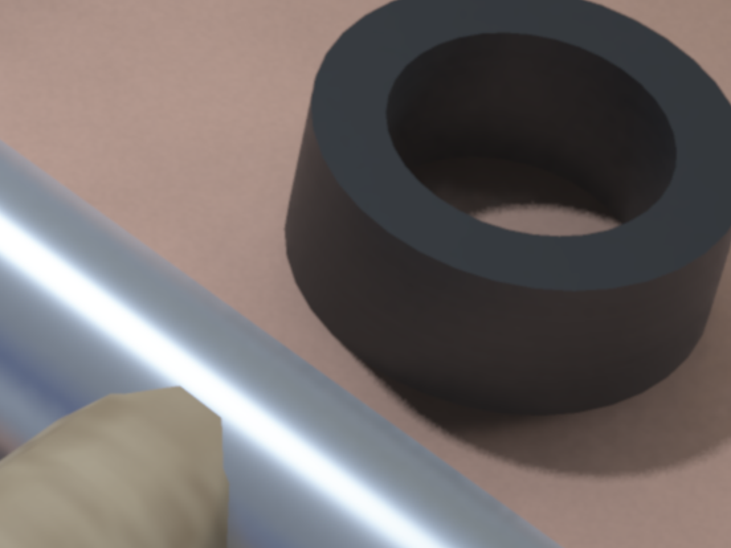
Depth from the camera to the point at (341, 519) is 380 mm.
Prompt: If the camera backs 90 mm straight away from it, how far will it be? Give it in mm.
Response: 470 mm

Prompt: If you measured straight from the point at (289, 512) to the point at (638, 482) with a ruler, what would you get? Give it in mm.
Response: 52 mm

